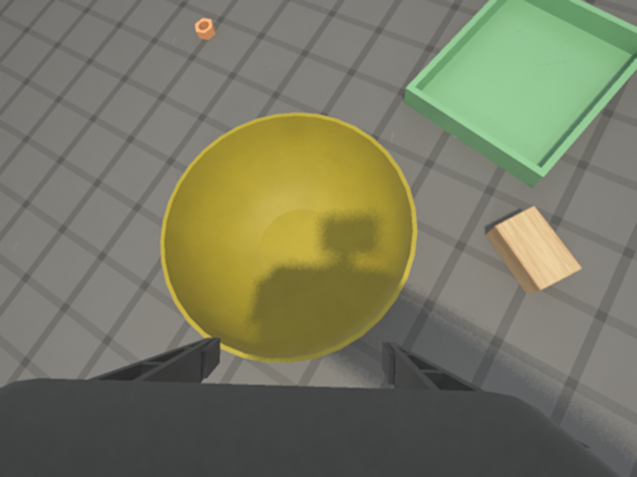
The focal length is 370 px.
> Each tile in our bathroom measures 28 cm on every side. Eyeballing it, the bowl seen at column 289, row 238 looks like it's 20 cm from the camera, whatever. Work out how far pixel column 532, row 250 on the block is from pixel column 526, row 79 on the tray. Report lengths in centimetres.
~17.8 cm
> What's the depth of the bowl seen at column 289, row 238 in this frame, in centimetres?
~33.9 cm
